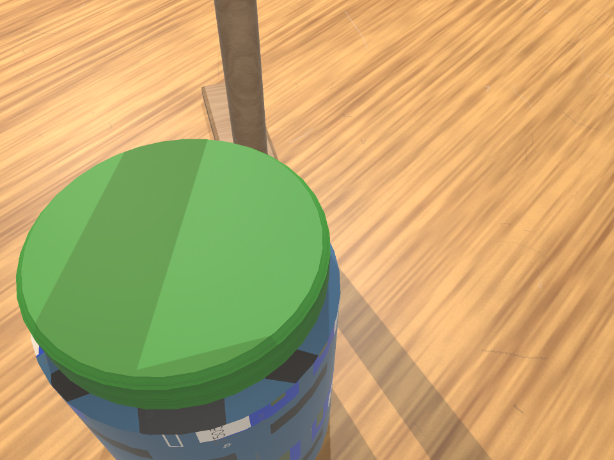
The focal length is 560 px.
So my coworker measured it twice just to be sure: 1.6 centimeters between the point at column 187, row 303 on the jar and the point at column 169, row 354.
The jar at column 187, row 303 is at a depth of 16 centimeters.
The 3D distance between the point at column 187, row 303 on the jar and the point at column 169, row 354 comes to 1.6 centimeters.
